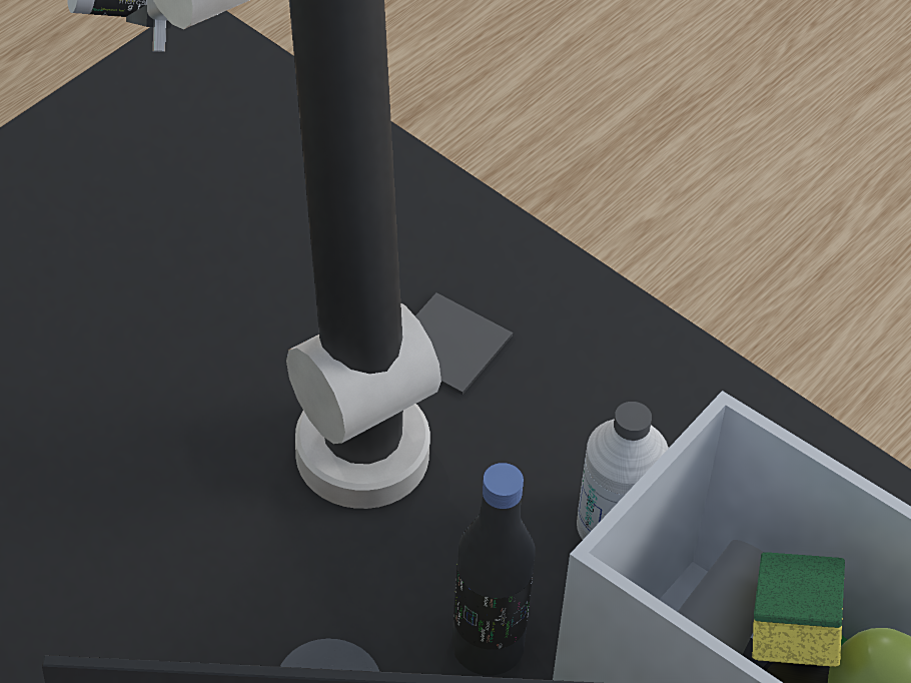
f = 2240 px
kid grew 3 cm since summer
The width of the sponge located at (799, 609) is 6 cm.
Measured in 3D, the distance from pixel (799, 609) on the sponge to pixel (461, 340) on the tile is 52 cm.
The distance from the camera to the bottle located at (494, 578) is 172 cm.
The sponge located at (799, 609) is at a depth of 162 cm.
